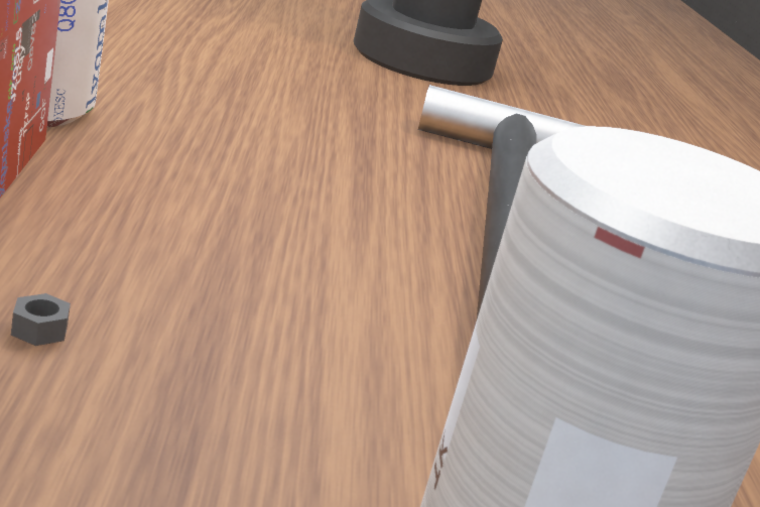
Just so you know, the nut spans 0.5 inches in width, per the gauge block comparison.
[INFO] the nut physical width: 0.5 inches
